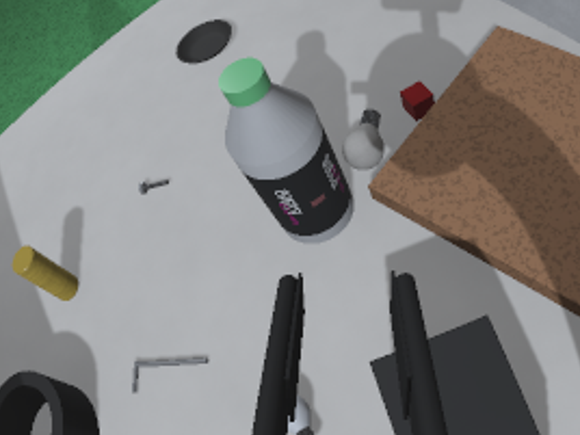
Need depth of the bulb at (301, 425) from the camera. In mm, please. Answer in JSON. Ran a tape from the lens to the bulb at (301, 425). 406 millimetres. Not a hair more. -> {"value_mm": 406}
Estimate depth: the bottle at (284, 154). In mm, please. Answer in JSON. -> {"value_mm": 393}
